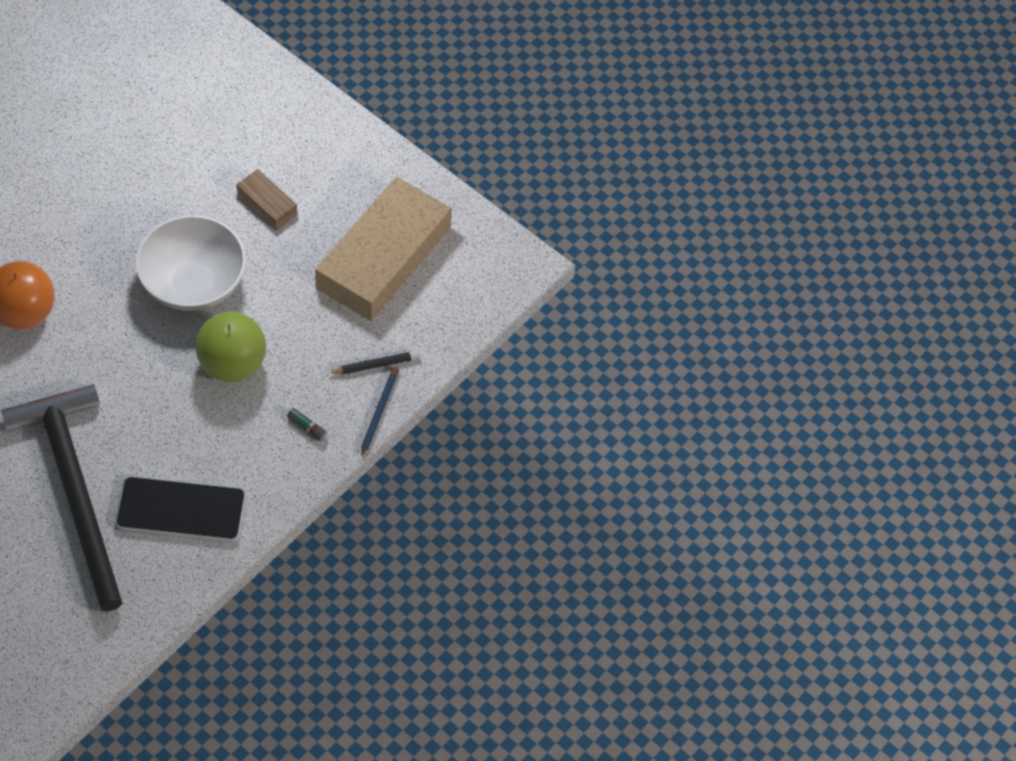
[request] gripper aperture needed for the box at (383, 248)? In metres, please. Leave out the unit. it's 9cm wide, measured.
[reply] 0.09
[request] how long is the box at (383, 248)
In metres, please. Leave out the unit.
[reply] 0.18
